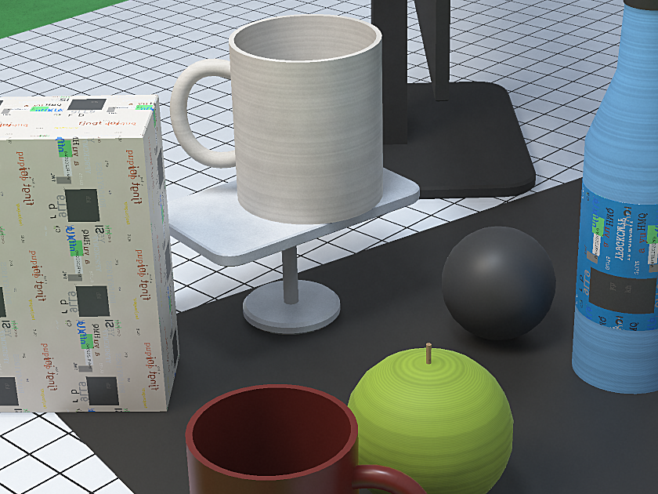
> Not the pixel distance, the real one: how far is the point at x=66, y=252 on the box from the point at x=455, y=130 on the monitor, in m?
around 0.457 meters
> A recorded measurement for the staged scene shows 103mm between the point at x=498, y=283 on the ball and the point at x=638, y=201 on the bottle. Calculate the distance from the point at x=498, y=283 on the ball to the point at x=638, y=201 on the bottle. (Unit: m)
0.103 meters
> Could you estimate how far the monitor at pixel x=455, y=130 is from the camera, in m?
around 1.139 meters
